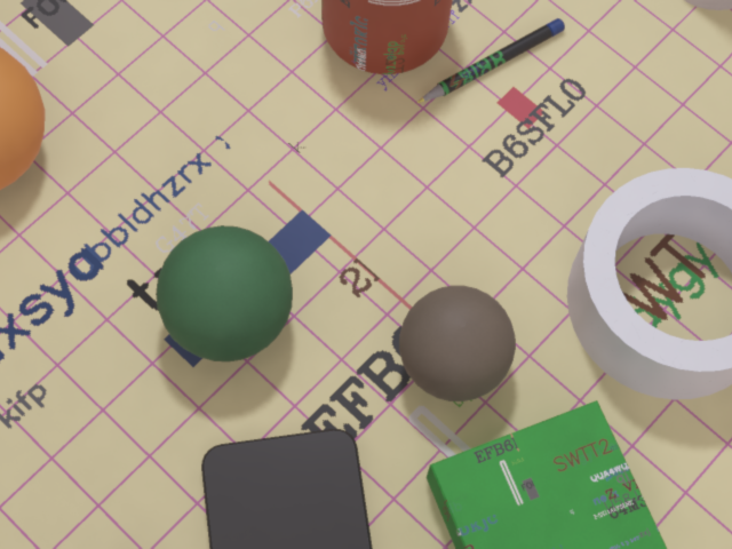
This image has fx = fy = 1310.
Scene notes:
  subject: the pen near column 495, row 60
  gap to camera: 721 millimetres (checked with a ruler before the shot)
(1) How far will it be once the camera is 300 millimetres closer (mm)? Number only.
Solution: 421
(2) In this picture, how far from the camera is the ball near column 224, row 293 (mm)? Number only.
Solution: 606
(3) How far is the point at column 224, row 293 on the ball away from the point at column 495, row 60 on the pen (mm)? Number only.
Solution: 219
